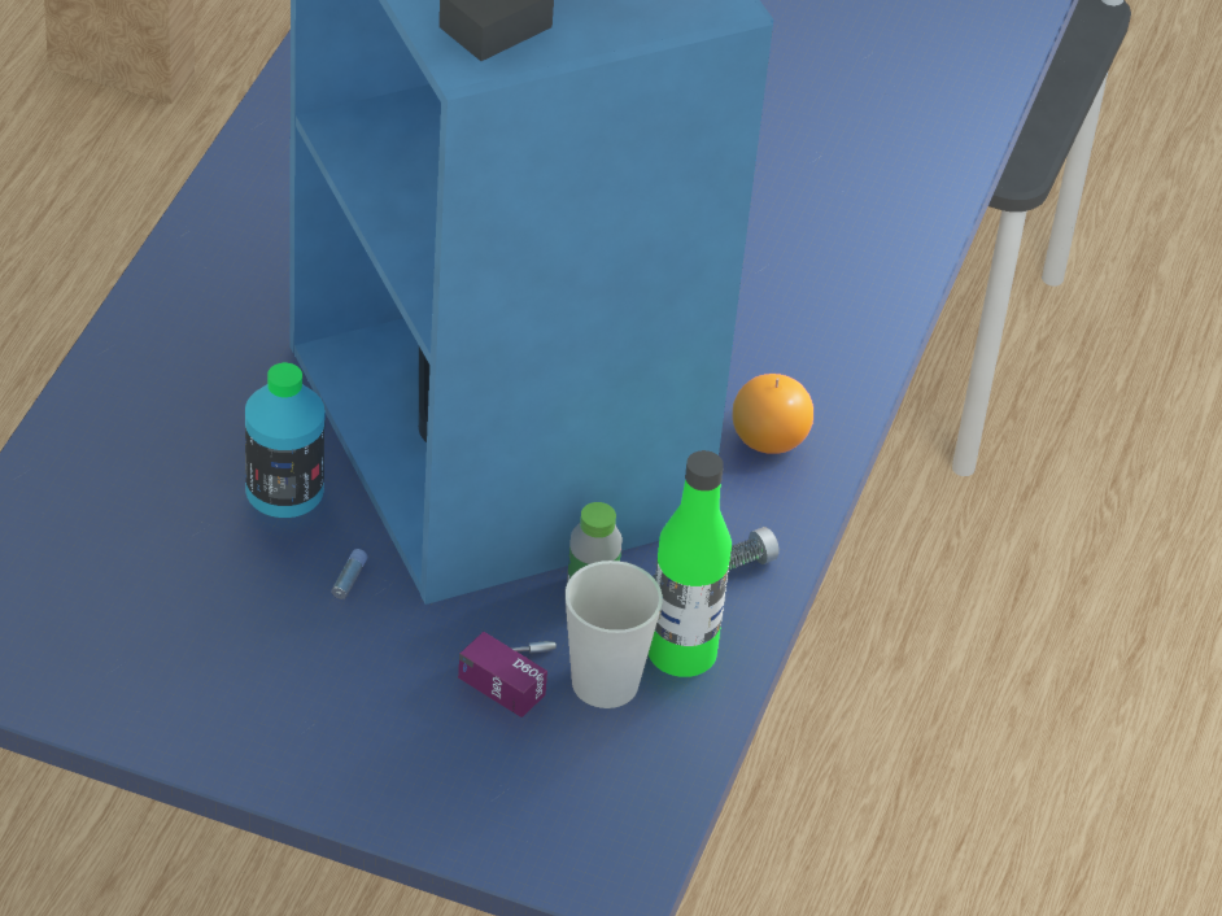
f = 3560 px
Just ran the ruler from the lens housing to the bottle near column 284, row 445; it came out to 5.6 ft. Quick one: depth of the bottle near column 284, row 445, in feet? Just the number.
5.6
